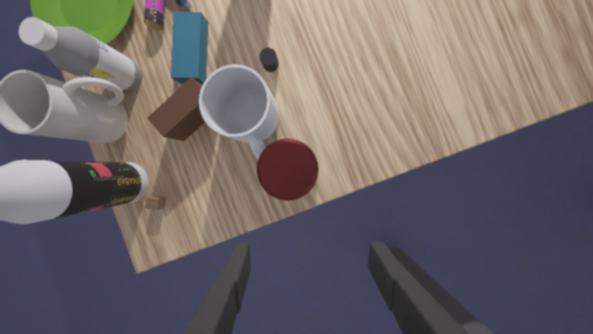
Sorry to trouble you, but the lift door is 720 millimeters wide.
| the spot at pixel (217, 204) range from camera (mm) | 368 |
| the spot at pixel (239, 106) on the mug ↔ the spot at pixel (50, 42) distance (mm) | 218 |
